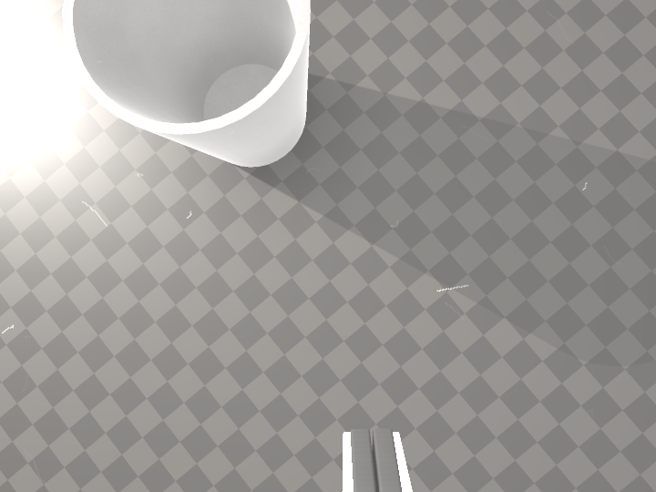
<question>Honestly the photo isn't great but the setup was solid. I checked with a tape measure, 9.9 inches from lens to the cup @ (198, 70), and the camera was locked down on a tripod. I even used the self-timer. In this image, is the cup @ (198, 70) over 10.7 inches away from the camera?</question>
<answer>No</answer>
